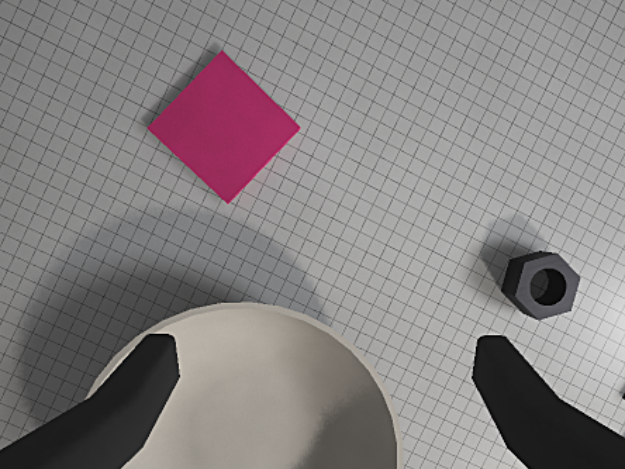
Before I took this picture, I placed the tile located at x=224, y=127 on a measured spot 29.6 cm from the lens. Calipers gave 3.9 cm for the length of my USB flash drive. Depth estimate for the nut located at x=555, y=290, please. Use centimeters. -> 30.2 cm
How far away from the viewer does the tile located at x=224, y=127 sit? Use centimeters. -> 29.6 cm
